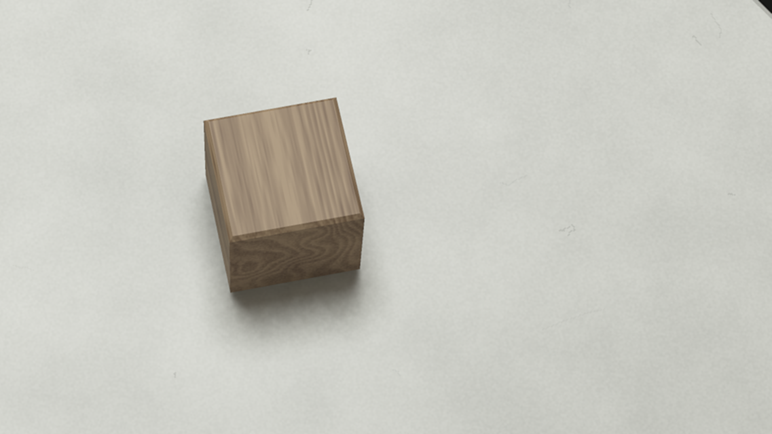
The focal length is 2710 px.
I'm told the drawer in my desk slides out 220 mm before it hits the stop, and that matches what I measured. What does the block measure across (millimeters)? ~32 mm
